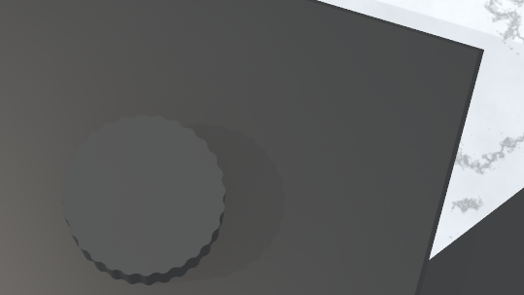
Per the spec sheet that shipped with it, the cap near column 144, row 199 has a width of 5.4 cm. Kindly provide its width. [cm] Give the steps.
Actual span = 5.4 cm (given)
Answer: 5.4 cm
